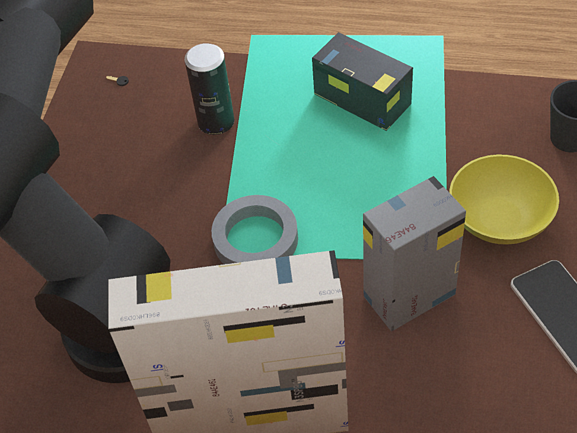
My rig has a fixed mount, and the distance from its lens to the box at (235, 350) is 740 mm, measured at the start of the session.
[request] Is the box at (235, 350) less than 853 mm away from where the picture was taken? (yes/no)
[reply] Yes
